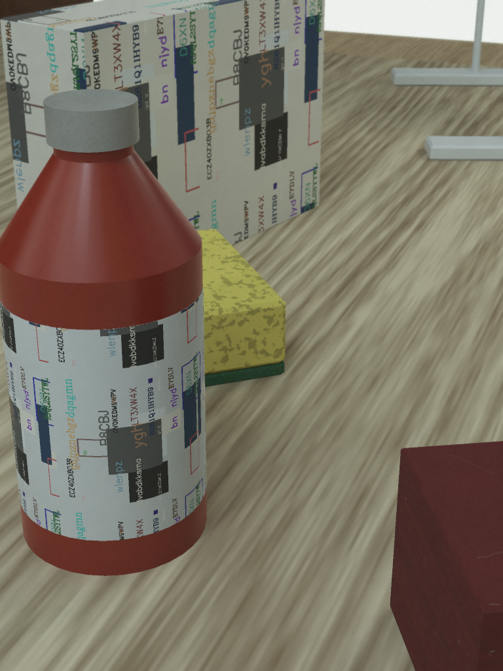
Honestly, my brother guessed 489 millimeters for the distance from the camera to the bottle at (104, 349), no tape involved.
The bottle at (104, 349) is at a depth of 357 millimeters.
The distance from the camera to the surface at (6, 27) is 576 millimeters.
